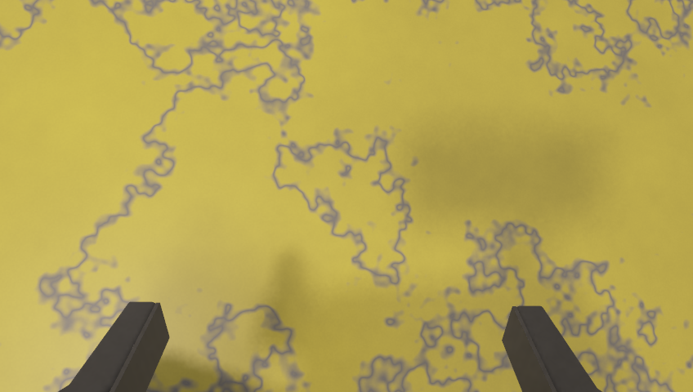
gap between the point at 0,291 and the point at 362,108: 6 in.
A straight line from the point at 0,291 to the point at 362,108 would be 6 in long.
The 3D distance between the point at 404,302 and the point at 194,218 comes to 3 in.
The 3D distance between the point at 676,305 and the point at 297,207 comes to 7 in.
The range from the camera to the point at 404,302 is 7 in.
